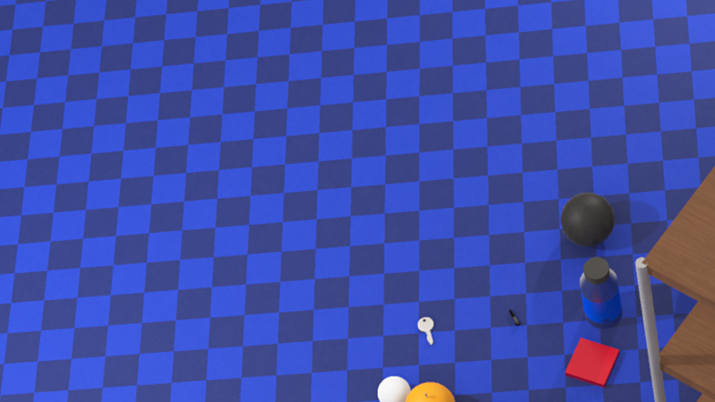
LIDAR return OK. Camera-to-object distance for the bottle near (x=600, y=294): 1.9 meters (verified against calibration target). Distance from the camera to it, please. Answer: 1.9 meters
